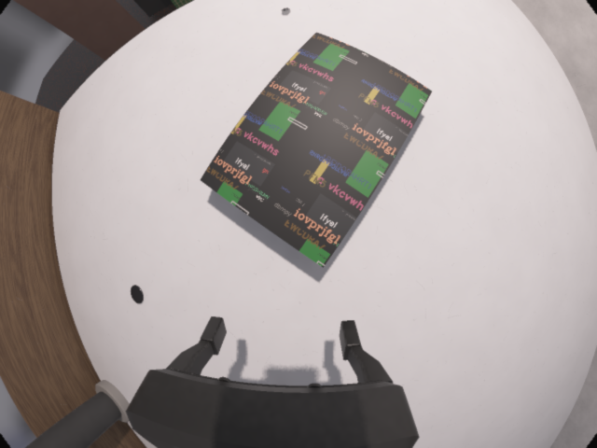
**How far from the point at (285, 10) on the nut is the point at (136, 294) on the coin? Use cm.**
39 centimetres

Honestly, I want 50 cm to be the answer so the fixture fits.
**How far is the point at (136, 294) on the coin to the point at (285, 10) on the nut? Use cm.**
39 centimetres

